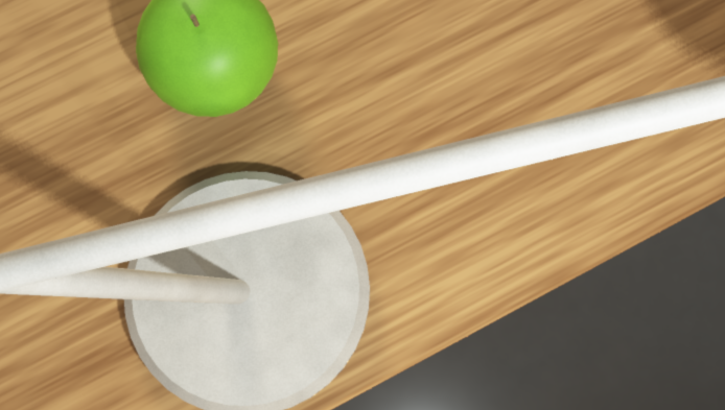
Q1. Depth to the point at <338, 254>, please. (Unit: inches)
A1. I'd estimate 20.2 inches.

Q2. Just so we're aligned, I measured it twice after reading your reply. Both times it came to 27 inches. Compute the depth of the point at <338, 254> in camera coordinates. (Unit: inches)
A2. That's 27 inches.

